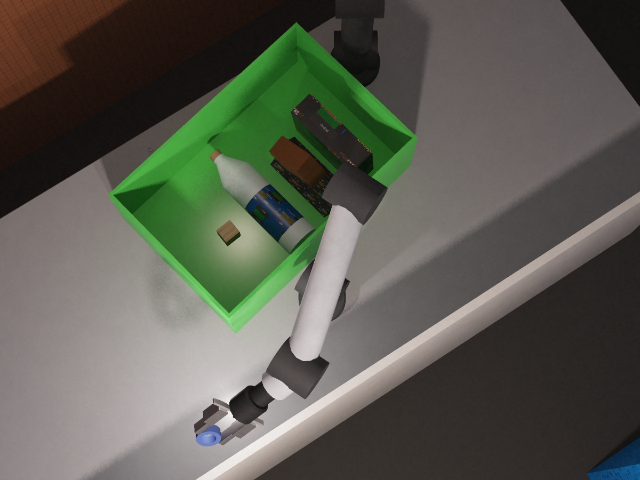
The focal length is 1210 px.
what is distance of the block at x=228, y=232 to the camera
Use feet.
9.5 ft
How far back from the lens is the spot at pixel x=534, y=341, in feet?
11.6 ft
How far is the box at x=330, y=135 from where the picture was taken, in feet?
9.3 ft
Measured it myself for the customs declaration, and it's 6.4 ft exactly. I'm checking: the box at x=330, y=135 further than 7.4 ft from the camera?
no
